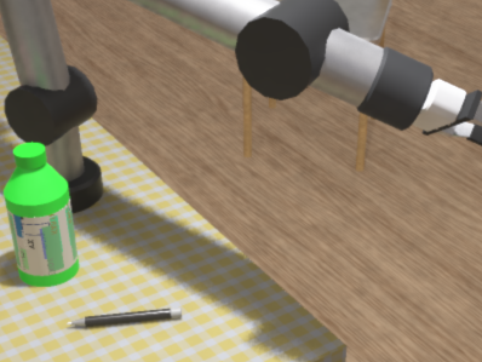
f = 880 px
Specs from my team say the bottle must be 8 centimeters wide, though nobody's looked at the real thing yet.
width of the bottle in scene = 6 centimeters
